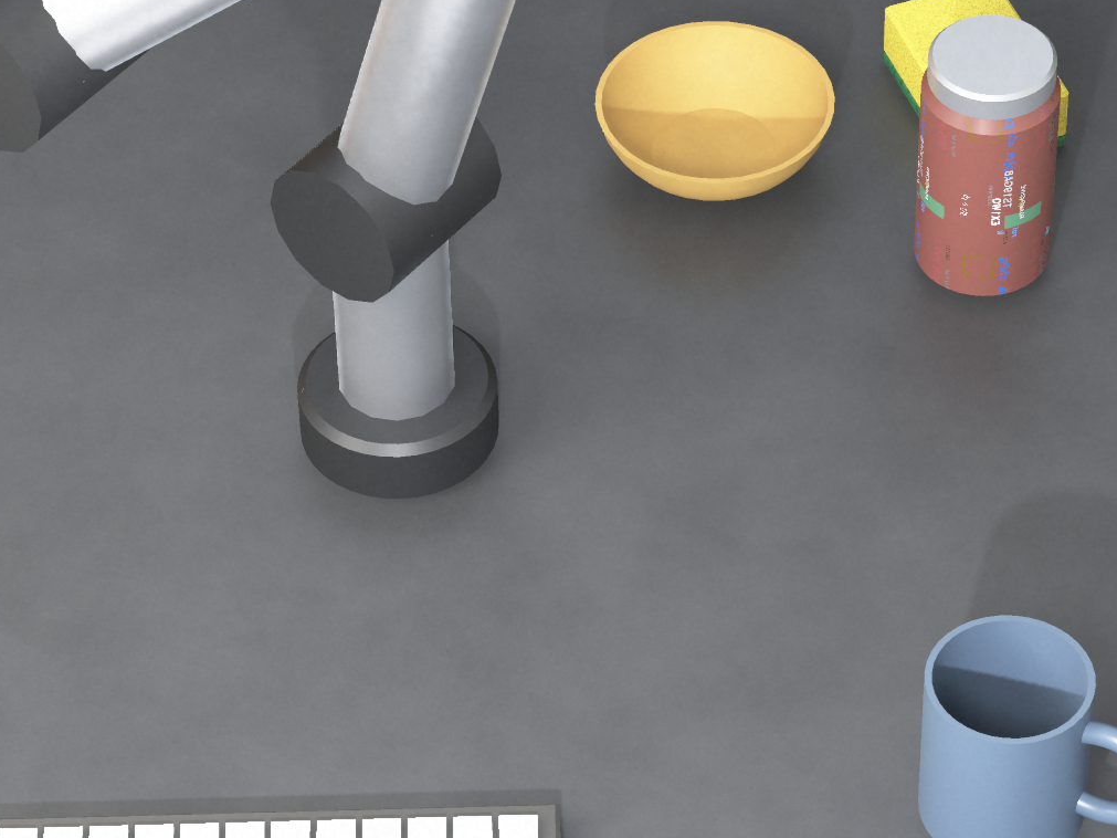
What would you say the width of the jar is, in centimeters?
Approximately 6cm.
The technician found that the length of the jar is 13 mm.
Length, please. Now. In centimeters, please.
It looks closer to 13cm, so I'd double-check that 13 mm.
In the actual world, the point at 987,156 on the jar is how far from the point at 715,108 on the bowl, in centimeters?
Approximately 20cm.
